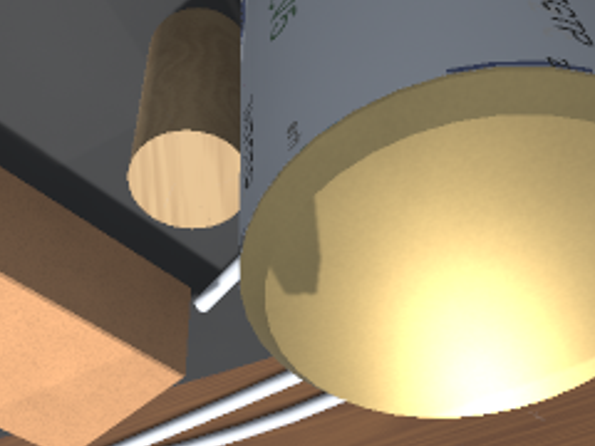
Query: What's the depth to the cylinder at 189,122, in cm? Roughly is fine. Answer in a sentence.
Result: The cylinder at 189,122 sits about 17 cm away.
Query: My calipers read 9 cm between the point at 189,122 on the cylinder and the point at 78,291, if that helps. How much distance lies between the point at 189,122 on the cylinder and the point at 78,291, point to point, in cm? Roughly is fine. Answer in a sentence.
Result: I get 9 cm.
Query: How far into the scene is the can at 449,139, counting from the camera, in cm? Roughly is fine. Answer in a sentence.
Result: The camera is 11 cm from the can at 449,139.
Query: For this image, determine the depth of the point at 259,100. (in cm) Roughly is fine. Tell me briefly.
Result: 15 cm from the camera.
